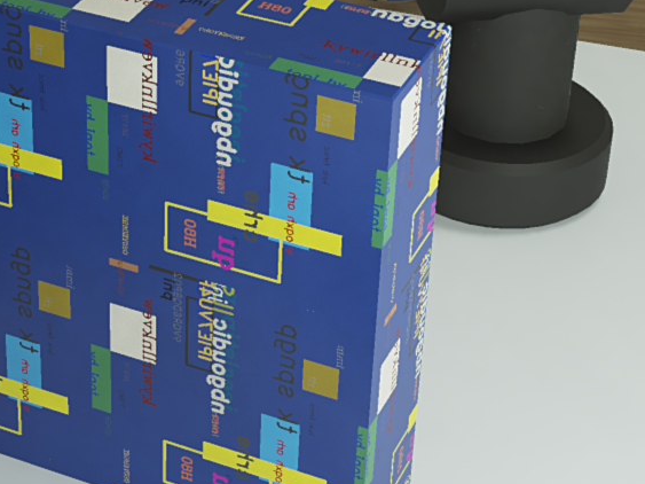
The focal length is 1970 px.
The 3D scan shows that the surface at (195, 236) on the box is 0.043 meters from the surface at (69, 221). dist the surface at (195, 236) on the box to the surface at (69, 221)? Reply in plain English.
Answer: From the surface at (195, 236) on the box to the surface at (69, 221) it is 0.043 meters.
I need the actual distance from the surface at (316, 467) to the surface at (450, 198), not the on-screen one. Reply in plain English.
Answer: Measured point to point, the surface at (316, 467) and the surface at (450, 198) are 0.205 meters apart.
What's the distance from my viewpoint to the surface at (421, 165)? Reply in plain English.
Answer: Measured from the camera, the surface at (421, 165) is 0.571 meters away.
